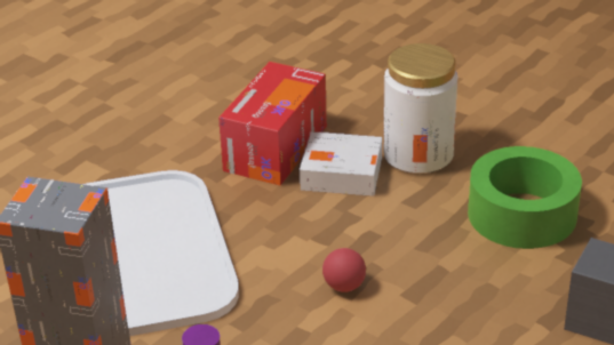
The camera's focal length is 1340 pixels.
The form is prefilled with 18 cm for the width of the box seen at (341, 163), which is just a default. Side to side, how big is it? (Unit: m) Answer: approximately 0.08 m
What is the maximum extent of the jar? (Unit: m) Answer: approximately 0.14 m
